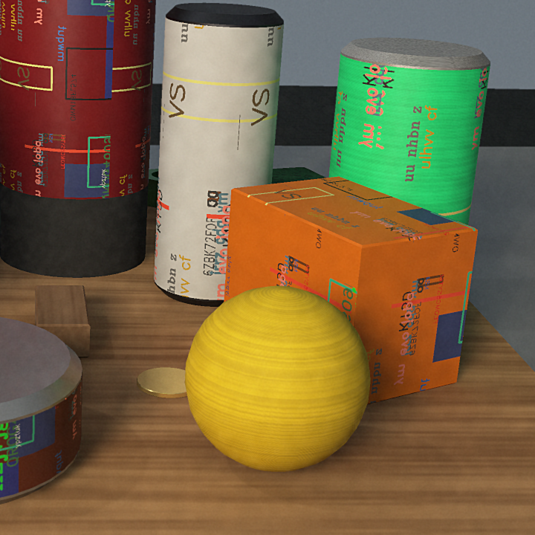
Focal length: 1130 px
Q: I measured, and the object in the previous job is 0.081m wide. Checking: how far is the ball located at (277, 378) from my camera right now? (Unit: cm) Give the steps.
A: Actual size ≈ 5.9 cm
Endpoints: (185, 378), (369, 378)
Size in pixels = 369 - 185 = 184 px
Distance from the camera = focal length · actual size / size in pixels = 1130 · 5.9 / 184 = 36.2 cm
